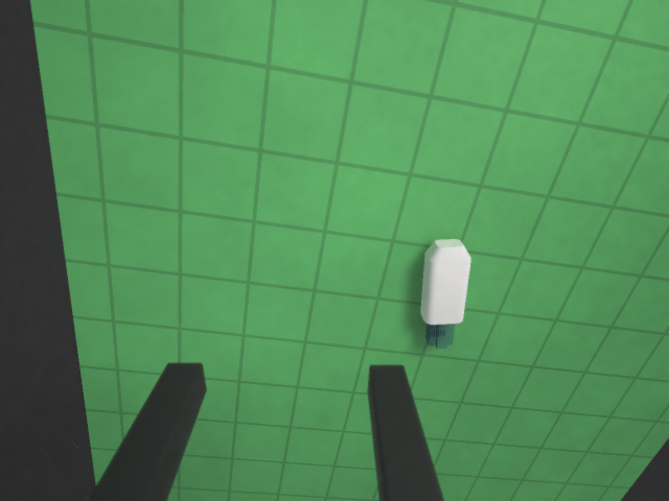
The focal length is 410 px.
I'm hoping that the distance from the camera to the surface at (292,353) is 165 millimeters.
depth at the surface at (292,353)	208 millimeters
